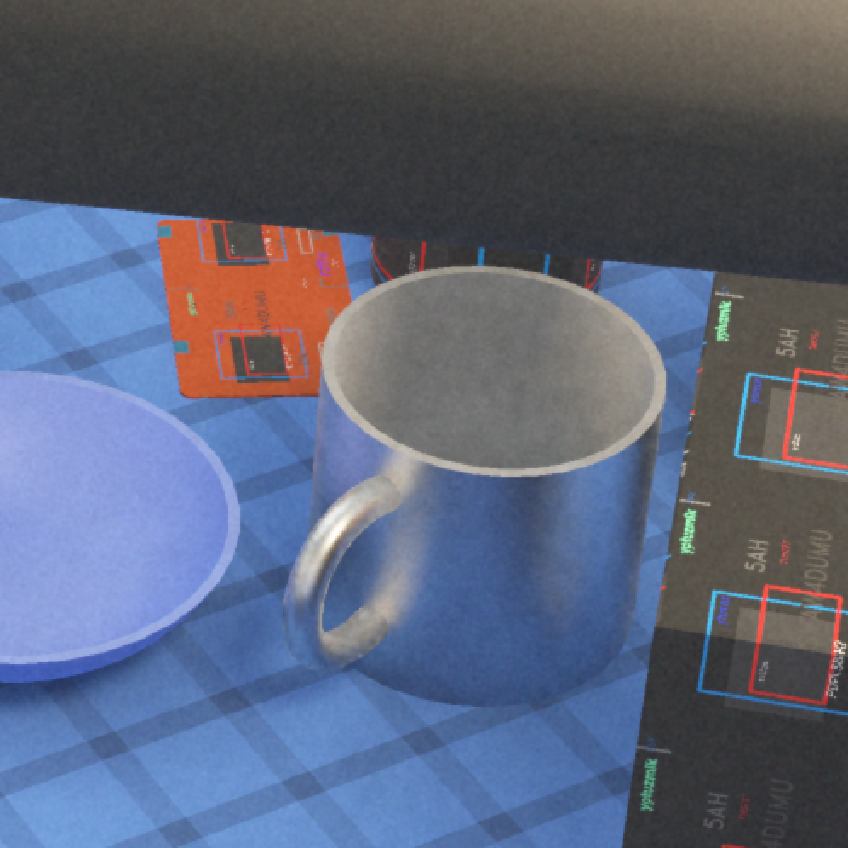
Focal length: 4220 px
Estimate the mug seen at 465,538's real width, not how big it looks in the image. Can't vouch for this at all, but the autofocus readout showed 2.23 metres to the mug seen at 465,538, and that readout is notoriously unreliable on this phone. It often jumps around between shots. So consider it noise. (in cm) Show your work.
Depth: about 109.3 cm
Edges: (314, 460), (647, 512)
Span in the image = sqrt((647 - 314)^2 + (512 - 460)^2) = 337 px
Actual span = depth * span in the image / focal length = 109.3 * 337 / 4220 = 8.7 cm
